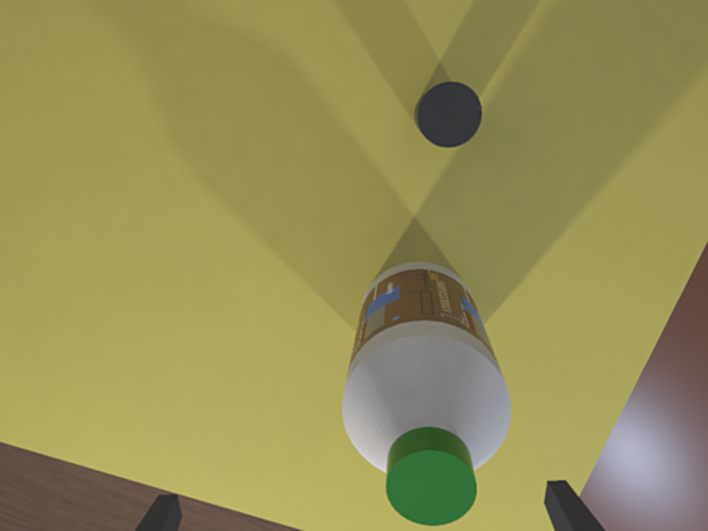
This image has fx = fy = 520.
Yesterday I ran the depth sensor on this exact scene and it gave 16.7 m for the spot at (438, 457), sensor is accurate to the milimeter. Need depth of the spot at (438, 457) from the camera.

It looks closer to 16.7 centimetres, so I'd double-check that 16.7 m.

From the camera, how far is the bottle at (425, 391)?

Estimated at 19 centimetres.

